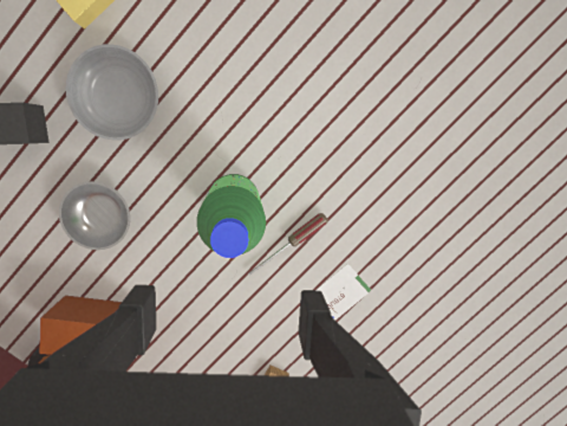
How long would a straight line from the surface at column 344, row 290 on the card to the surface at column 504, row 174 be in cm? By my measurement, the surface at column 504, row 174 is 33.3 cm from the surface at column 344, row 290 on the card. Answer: 33.3 cm
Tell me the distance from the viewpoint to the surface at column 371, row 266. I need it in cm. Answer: 63.2 cm
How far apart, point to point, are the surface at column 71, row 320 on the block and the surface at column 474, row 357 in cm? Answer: 72 cm
